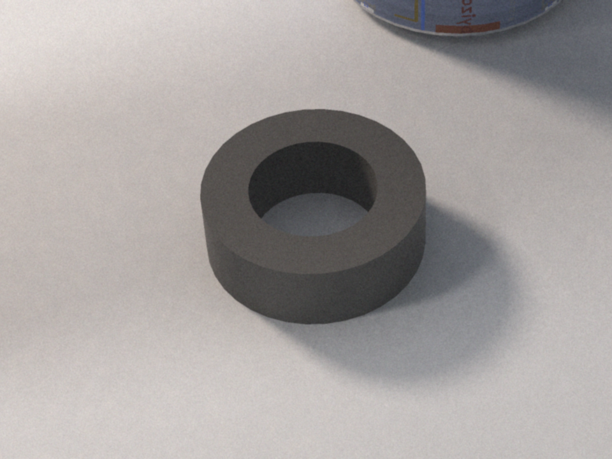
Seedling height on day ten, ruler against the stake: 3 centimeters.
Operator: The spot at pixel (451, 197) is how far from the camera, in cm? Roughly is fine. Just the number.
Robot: 43
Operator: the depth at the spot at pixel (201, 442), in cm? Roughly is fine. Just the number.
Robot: 38
